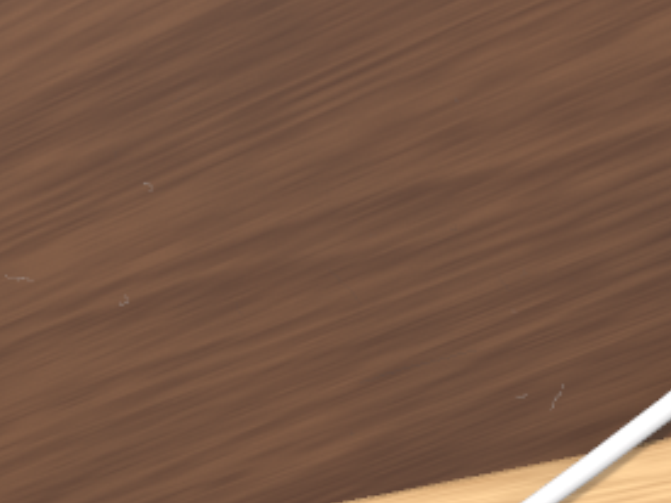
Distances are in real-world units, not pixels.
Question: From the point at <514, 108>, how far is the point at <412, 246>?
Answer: 40 mm

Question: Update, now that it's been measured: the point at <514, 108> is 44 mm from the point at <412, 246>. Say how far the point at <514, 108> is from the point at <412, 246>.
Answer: 44 mm

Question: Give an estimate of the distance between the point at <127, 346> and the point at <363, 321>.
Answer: 64 mm

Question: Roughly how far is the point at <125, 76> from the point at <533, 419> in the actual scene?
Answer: 140 mm

